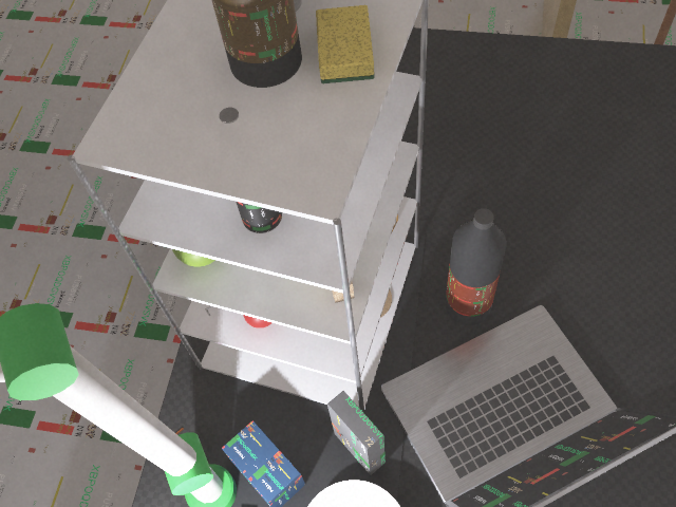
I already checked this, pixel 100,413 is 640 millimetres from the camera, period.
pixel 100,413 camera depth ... 640 millimetres.
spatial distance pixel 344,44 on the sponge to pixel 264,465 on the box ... 545 millimetres.
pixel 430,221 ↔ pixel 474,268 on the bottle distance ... 253 millimetres.
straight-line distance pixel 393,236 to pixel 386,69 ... 375 millimetres.
